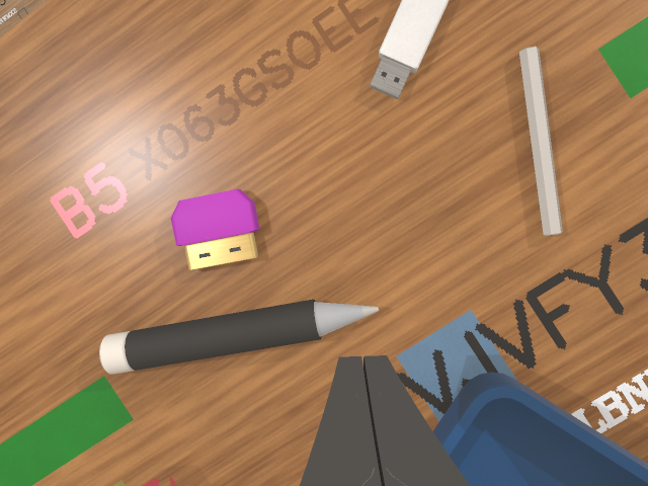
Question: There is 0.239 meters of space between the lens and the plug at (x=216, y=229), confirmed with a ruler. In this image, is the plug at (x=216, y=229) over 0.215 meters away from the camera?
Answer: yes

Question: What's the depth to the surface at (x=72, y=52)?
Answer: 0.251 meters

